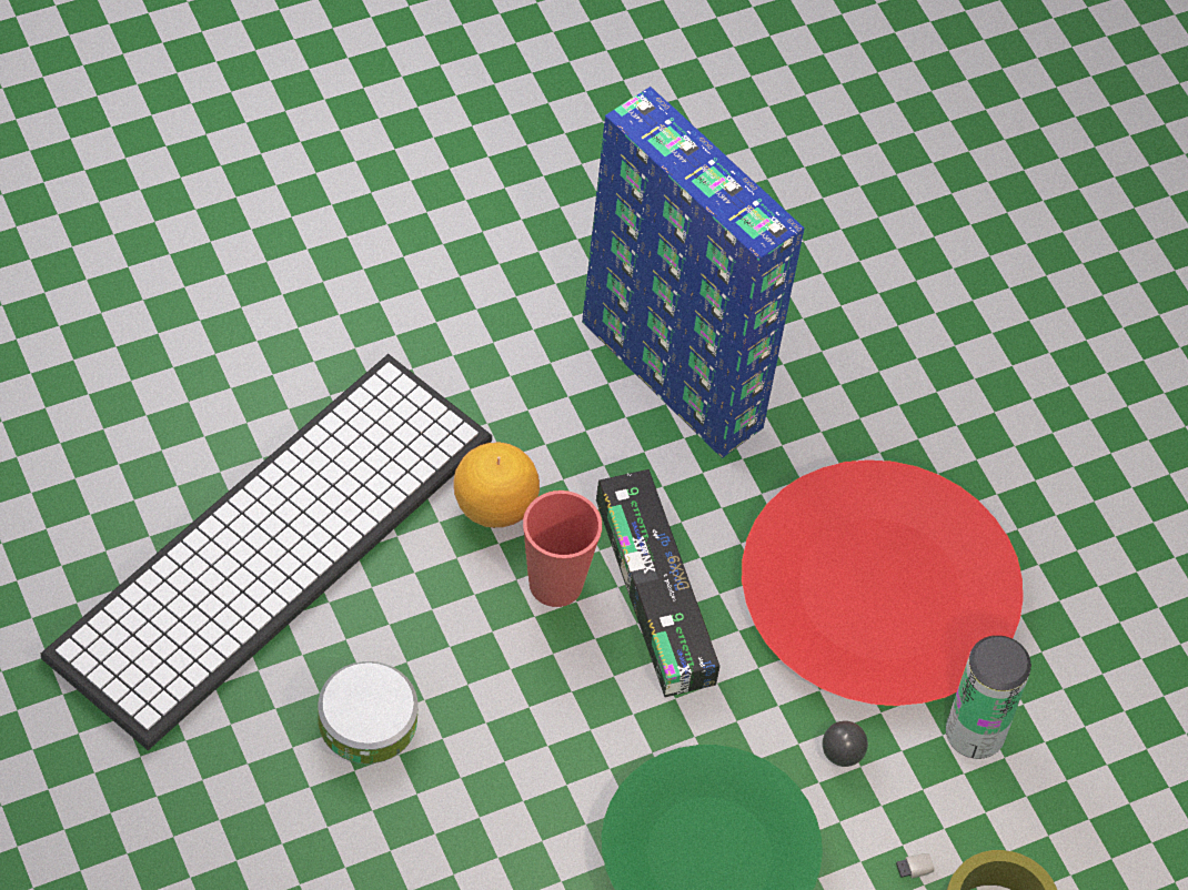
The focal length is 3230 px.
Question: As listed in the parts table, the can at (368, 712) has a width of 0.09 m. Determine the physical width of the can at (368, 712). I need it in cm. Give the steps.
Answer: True span ~ 9.0 cm (as stated)
There's nothing to calculate: the width is 9.0 cm.
